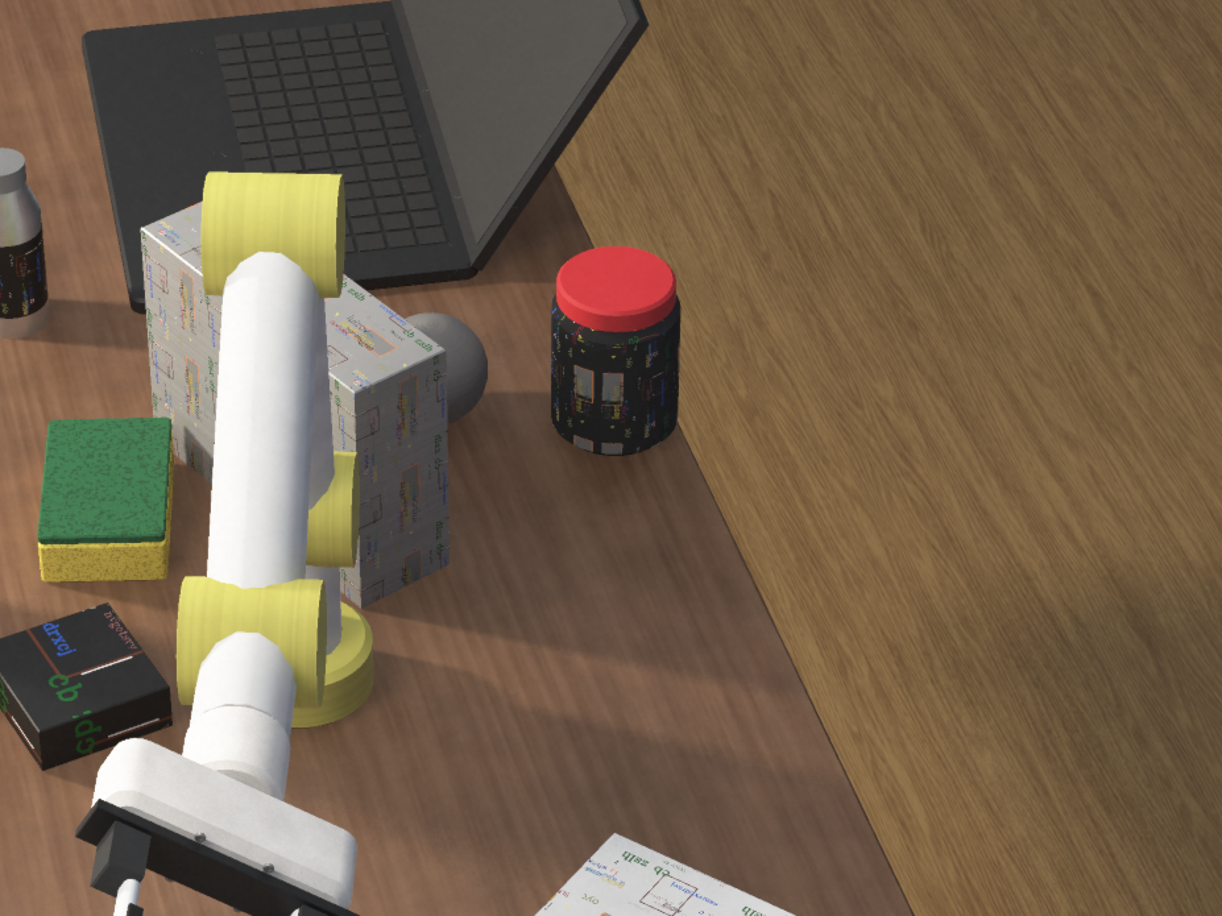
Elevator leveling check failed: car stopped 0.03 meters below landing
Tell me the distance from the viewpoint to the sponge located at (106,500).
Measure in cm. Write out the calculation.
Physical span: about 7.3 cm
Endpoints: (41, 500), (172, 500)
Span in pixels = 172 - 41 = 131 px
Focal length: about 4150 px
Distance from the camera = focal length * physical span / span in pixels = 4150 * 7.3 / 131 = 231.3 cm
